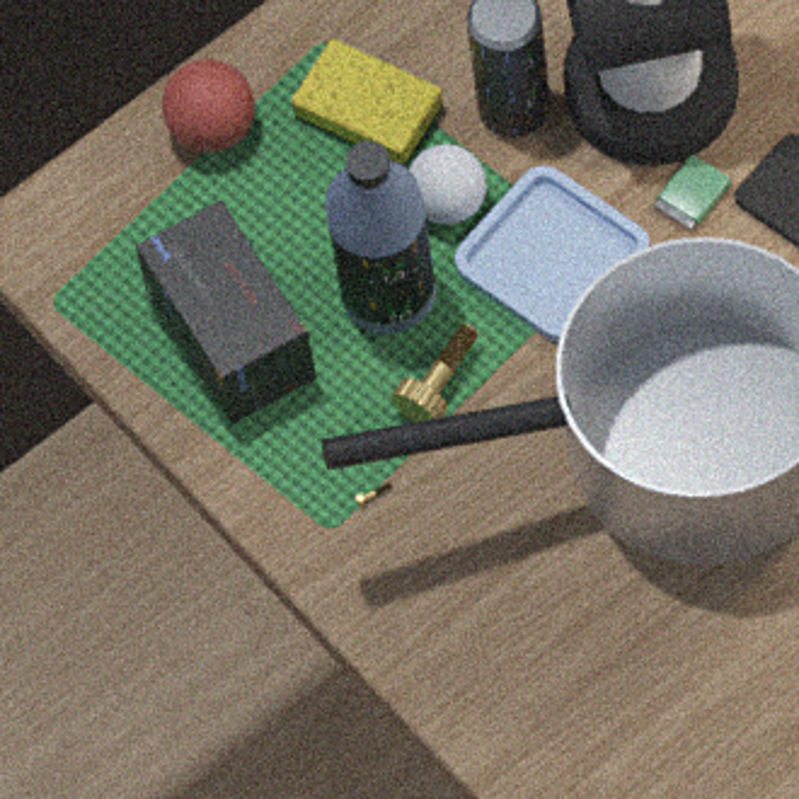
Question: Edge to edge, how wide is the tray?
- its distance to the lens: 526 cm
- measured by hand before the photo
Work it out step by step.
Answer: Depth: about 526.0 cm, as given
Endpoints: (499, 305), (596, 198)
Apparent span = sqrt((596 - 499)^2 + (305 - 198)^2) = 144 px
Focal length: about 5990 px
Real span = depth * apparent span / focal length = 526.0 * 144 / 5990 = 12.6 cm
